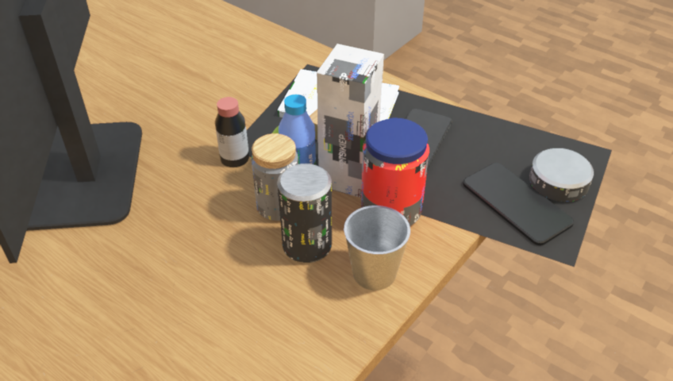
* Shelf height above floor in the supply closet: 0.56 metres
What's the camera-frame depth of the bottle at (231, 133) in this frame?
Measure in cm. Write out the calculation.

Actual size ≈ 4.1 cm
Edge pixels: (217, 134), (245, 130)
Apparent size = √((245 - 217)² + (134 - 130)²) = 28 px
Focal length ≈ 710 px
Distance from the camera = focal length · actual size / apparent size = 710 · 4.1 / 28 = 104.0 cm
